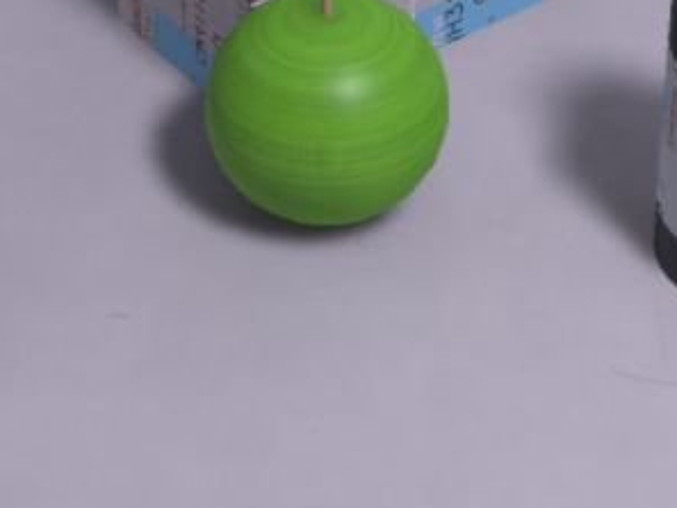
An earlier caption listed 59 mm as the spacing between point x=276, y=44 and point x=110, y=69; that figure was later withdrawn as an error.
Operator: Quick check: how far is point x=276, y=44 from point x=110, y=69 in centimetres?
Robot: 9.1
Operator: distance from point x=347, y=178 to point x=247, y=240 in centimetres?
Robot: 3.9
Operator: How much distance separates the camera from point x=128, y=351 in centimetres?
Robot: 87.9
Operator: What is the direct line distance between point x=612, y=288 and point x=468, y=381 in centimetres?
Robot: 5
